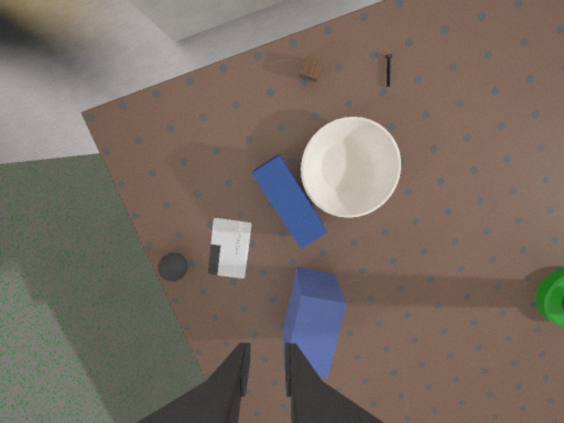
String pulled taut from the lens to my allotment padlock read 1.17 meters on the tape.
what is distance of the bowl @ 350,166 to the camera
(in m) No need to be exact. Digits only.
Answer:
0.45
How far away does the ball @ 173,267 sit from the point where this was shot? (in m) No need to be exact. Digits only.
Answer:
0.44
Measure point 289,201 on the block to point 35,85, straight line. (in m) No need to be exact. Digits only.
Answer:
1.3
